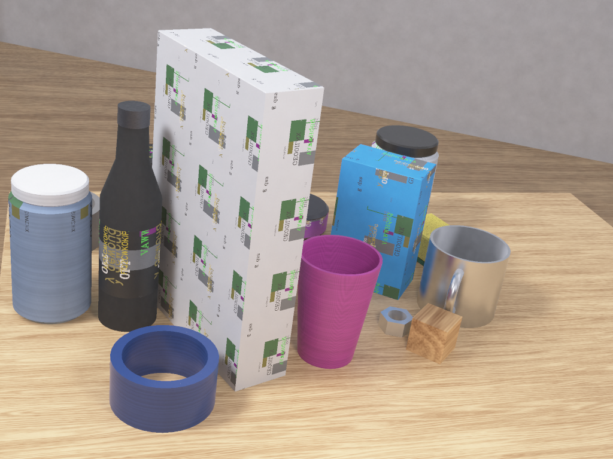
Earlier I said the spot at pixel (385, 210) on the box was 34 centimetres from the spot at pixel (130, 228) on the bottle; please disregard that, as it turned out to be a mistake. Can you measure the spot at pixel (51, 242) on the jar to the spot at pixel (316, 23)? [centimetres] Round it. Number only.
289
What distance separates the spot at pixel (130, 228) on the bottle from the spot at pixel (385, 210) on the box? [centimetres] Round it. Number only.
29
